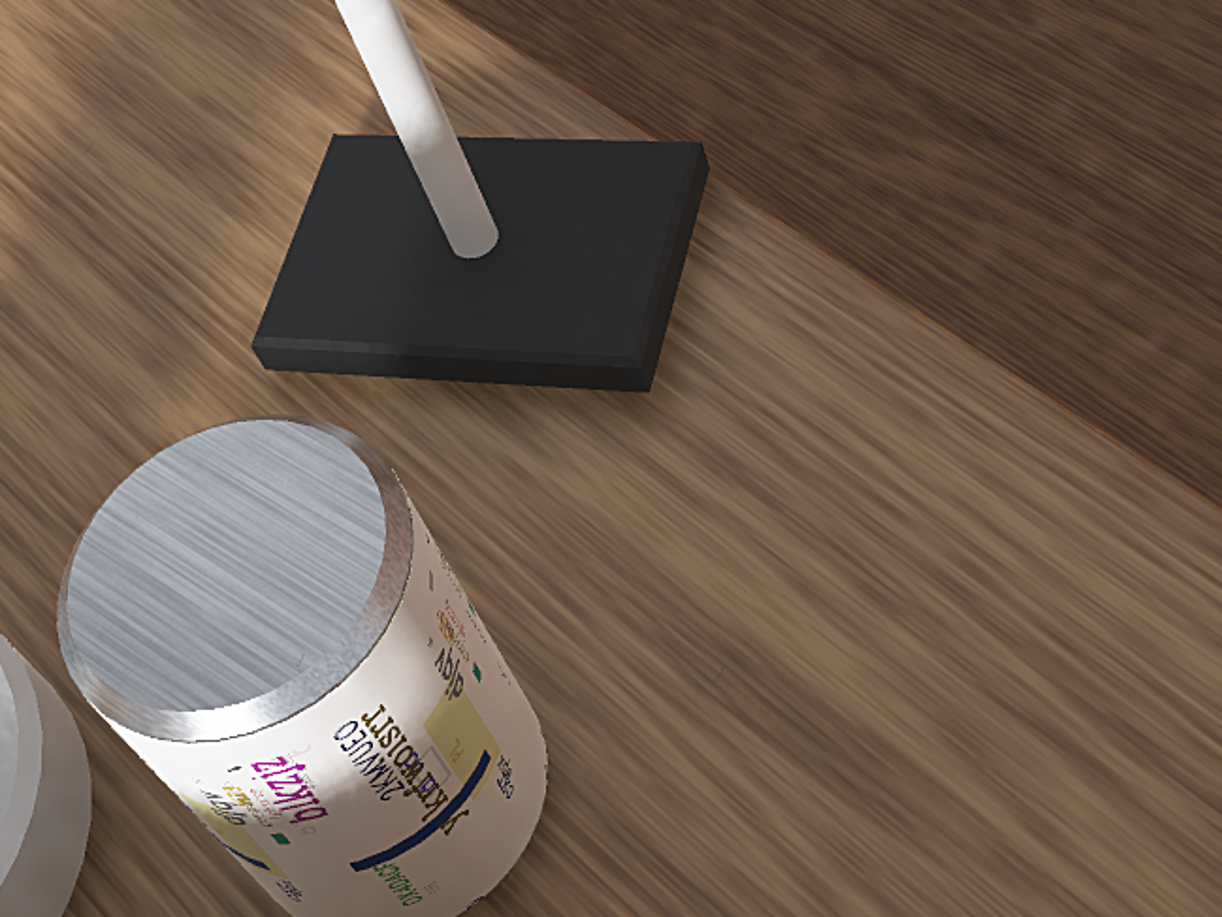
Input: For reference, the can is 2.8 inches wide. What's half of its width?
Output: 1.4 inches.
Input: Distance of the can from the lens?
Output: 15.9 inches.
